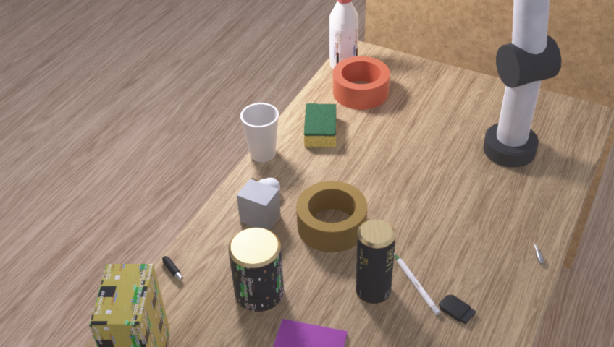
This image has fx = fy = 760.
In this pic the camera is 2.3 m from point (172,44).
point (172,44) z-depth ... 2.3 m
